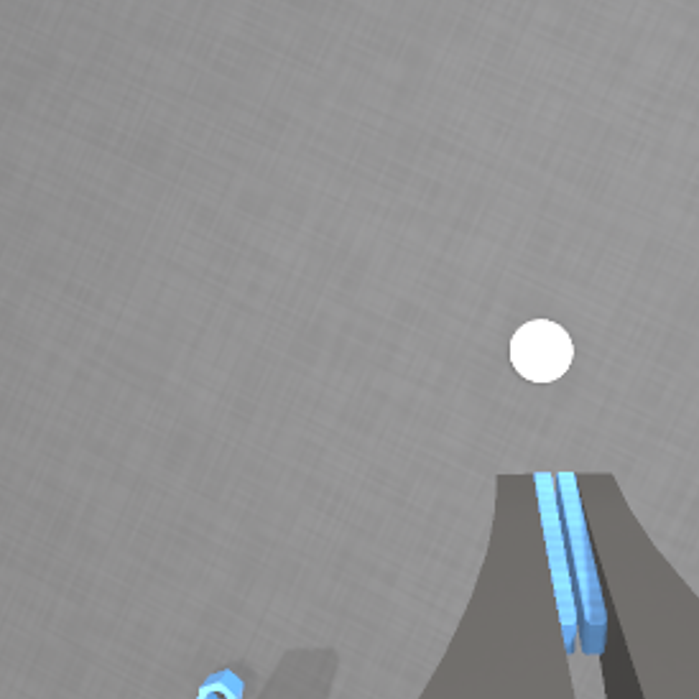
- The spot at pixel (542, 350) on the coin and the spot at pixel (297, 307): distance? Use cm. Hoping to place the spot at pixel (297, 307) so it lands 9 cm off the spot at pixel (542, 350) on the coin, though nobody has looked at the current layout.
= 8.6
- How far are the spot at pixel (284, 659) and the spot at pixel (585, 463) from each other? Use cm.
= 12.5
